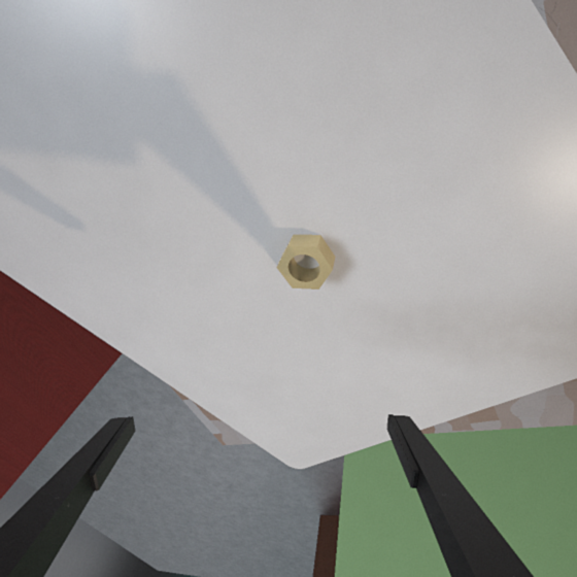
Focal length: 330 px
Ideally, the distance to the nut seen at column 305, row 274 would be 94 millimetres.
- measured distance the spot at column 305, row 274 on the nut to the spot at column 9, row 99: 174 millimetres
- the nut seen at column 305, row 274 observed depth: 182 millimetres
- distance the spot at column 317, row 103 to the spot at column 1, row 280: 564 millimetres
